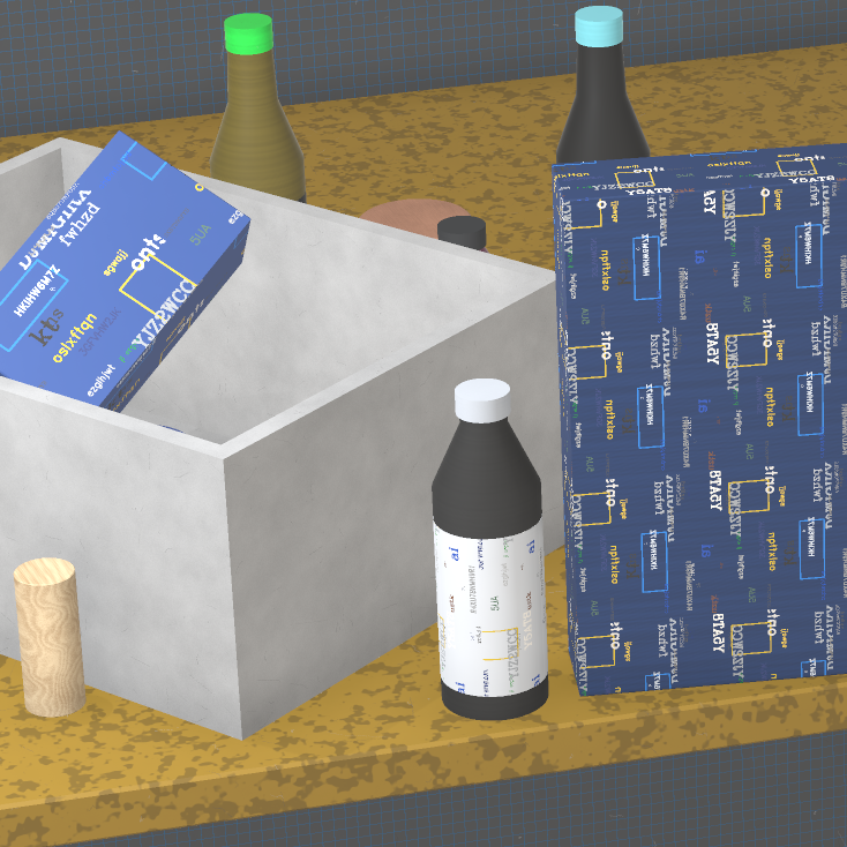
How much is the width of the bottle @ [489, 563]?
0.06 m

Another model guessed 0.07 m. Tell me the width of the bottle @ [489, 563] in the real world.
0.06 m

